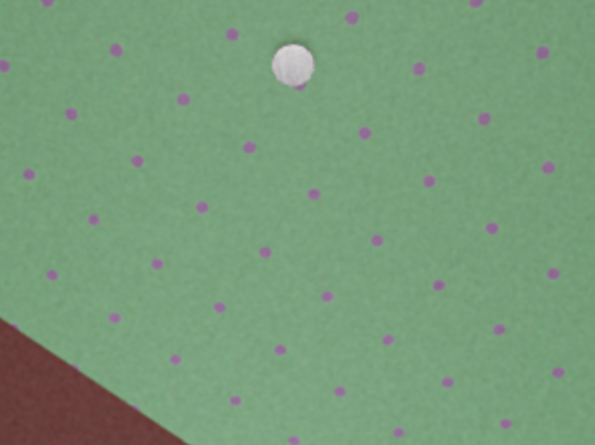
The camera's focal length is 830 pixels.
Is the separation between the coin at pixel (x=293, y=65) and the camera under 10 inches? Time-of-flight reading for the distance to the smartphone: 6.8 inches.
no

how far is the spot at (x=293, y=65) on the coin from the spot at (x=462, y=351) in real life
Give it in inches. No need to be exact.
6

